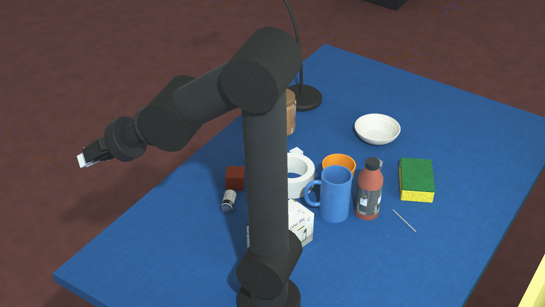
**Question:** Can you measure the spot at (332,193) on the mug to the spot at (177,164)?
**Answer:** It's about 5.1 feet.

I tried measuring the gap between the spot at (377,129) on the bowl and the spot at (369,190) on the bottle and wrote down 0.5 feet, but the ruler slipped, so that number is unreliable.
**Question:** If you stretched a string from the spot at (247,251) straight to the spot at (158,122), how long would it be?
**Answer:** Somewhere around 1 foot.

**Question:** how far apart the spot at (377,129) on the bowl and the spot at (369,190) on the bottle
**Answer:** roughly 1.1 feet

